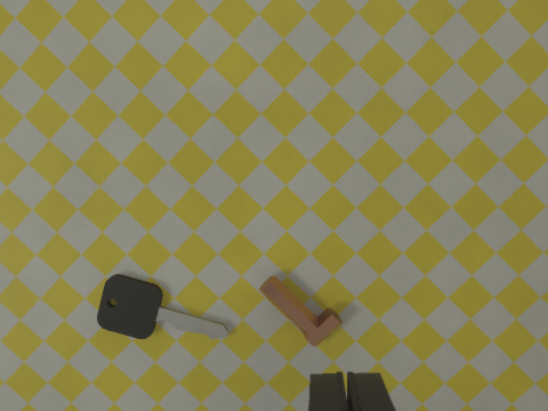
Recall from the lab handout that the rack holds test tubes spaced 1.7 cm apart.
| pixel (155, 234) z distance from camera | 25.5 cm |
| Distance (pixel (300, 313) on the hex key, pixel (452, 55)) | 12 cm |
